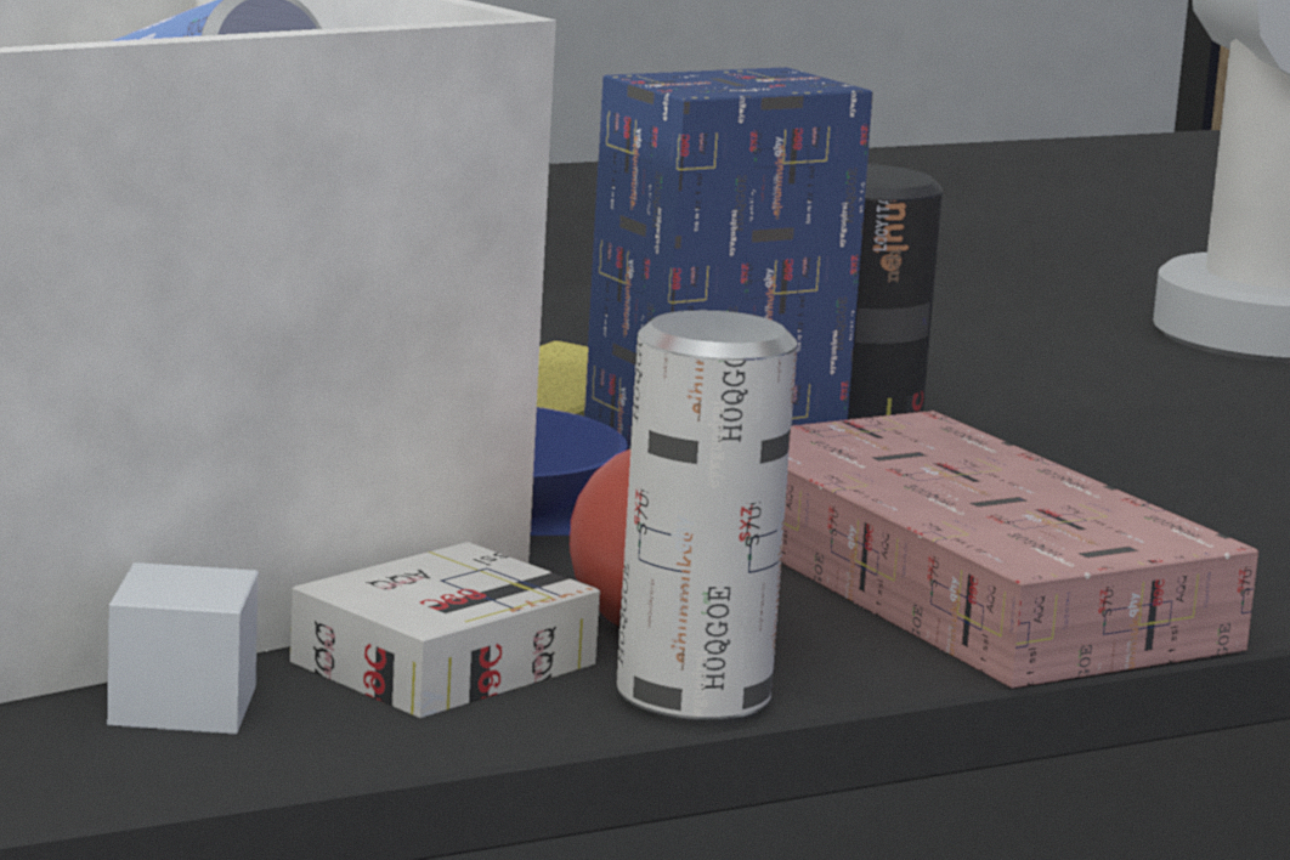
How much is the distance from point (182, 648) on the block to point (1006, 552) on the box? approximately 0.307 m
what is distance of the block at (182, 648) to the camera approximately 0.961 m
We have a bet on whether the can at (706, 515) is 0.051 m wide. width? approximately 0.052 m
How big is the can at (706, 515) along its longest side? approximately 0.139 m
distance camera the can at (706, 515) approximately 0.968 m
